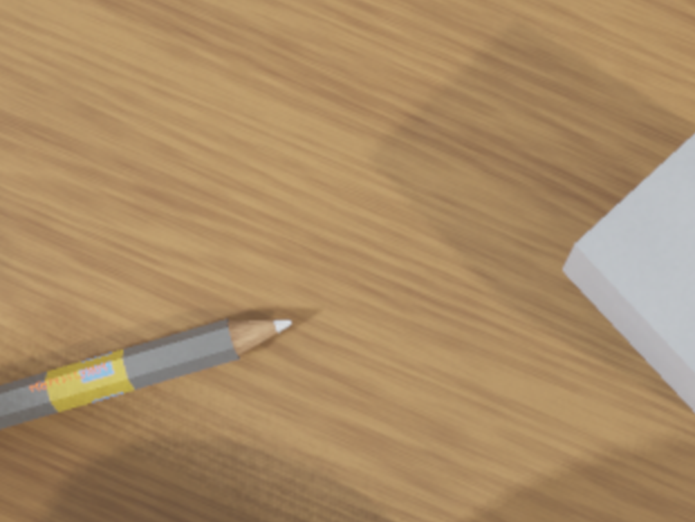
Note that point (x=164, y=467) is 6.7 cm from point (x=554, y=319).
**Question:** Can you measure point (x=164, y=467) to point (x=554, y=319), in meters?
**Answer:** 0.067 m.

